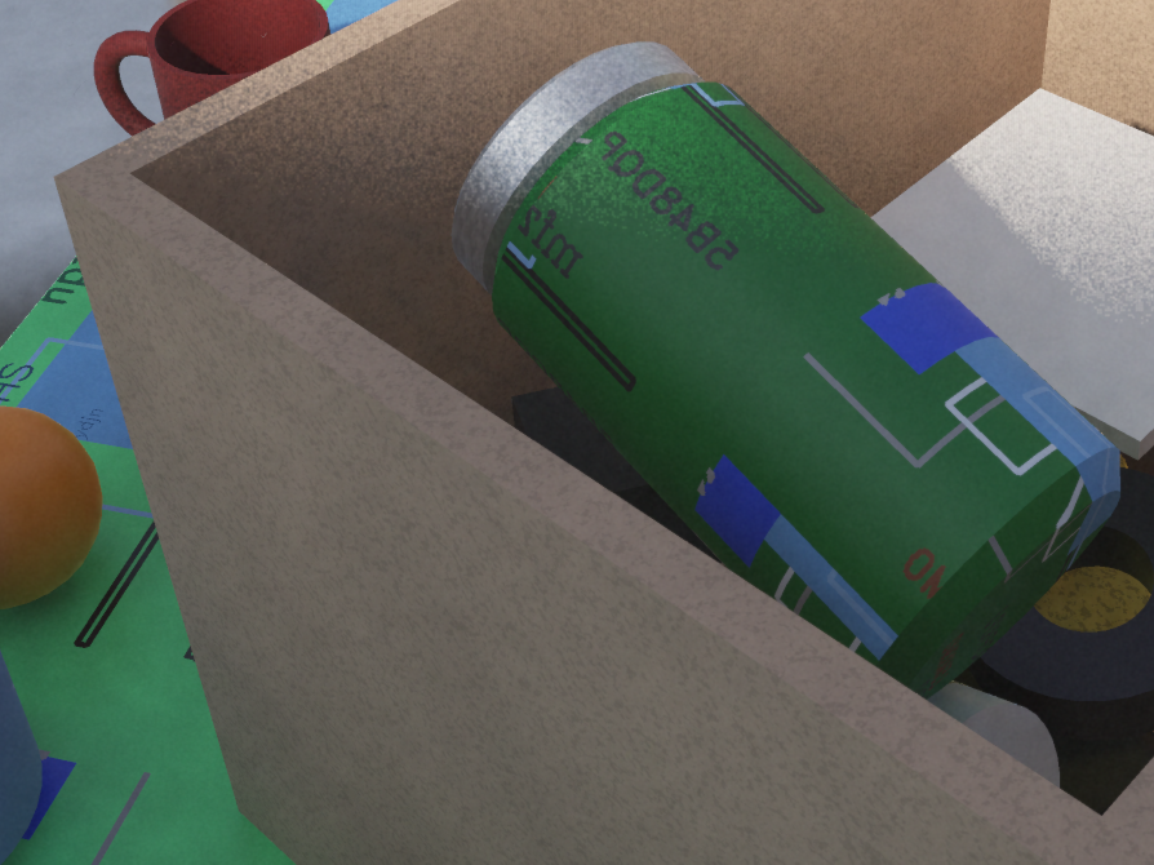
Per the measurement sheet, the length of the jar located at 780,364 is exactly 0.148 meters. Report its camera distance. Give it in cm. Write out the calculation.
Physical size = 14.8 cm (as stated)
Edges: (507, 120), (1030, 608)
Apparent size = √((1030 - 507)² + (608 - 120)²) = 715 px
Focal length ≈ 1870 px
Depth = focal length · physical size / apparent size = 1870 · 14.8 / 715 = 38.7 cm
